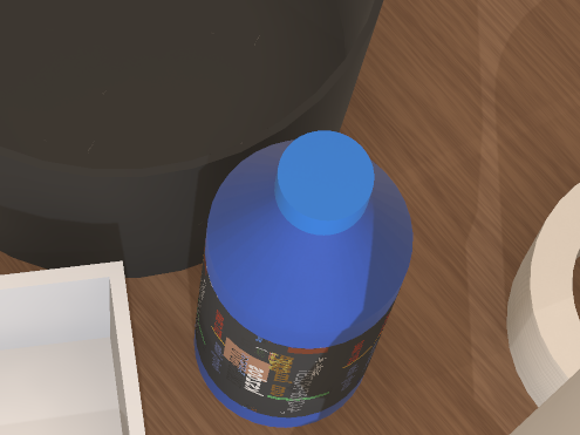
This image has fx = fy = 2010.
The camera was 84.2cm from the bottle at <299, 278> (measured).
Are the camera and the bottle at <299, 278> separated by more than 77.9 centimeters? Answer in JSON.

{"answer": true}

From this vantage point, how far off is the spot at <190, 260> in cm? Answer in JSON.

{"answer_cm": 102.3}

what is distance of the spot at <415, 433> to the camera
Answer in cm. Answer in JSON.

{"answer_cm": 101.3}

